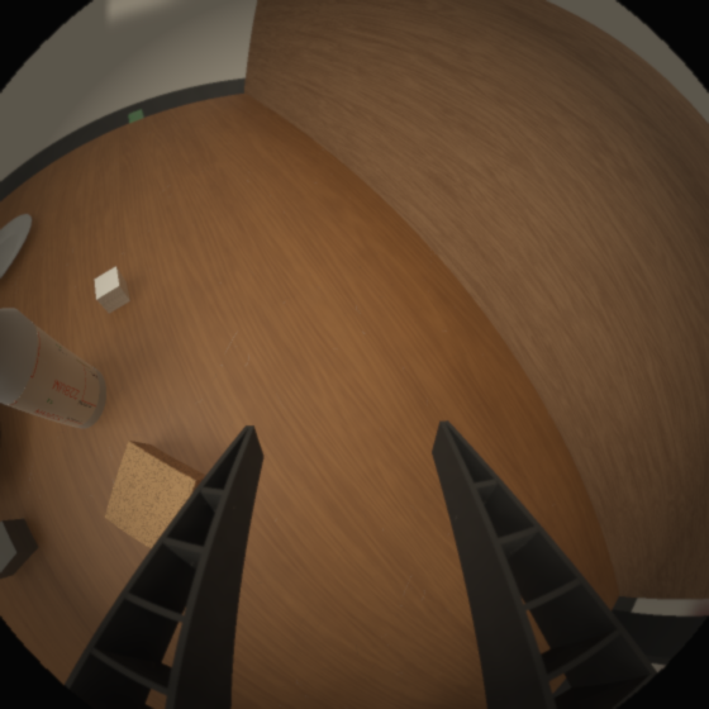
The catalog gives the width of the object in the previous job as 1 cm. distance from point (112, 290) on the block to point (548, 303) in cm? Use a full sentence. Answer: Taking depth into account, point (112, 290) on the block and point (548, 303) are 51.1 cm apart.
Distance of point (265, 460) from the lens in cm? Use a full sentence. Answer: Point (265, 460) has a depth from the camera of 22.9 cm.
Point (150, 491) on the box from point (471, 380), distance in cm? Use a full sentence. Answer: A straight line from point (150, 491) on the box to point (471, 380) would be 35.8 cm long.
